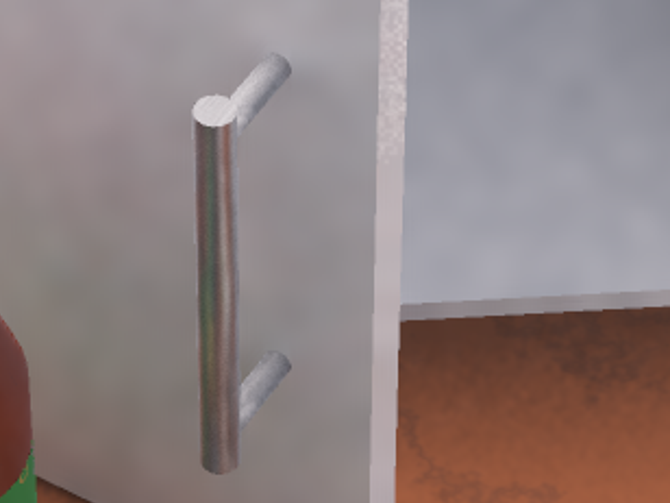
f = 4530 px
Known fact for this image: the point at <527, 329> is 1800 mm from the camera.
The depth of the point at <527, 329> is 1800 mm.
